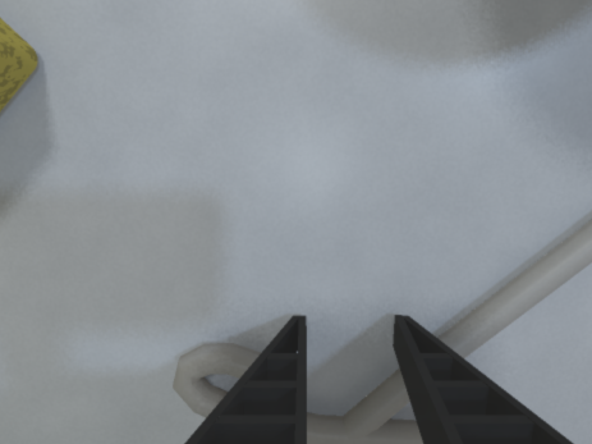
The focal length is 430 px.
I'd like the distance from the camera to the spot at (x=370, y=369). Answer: 103 millimetres
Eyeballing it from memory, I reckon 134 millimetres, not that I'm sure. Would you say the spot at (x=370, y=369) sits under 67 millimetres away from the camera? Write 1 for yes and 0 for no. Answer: 0
